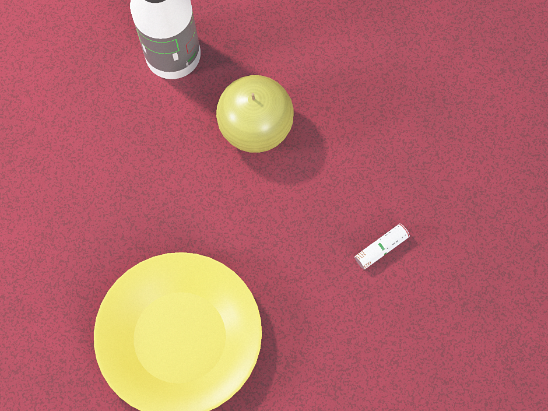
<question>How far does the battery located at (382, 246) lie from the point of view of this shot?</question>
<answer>It's roughly 96 centimetres from the lens.</answer>
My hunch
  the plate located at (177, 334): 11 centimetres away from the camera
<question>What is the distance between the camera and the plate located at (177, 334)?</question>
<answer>Estimated at 95 centimetres.</answer>
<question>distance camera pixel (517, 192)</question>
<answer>Roughly 99 centimetres.</answer>
